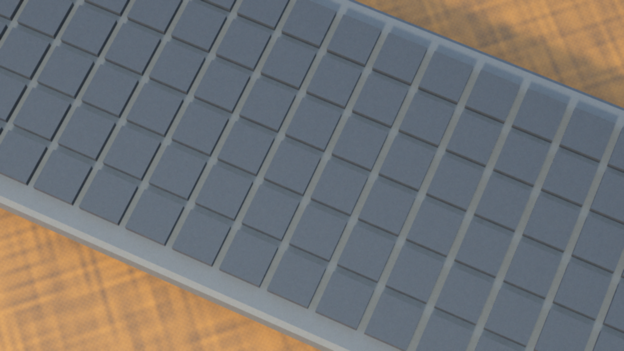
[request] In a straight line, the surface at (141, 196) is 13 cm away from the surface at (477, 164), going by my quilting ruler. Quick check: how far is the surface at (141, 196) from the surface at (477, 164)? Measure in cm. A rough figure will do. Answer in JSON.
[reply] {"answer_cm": 13}
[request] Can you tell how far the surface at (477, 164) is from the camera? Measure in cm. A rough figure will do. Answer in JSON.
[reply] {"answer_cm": 49}
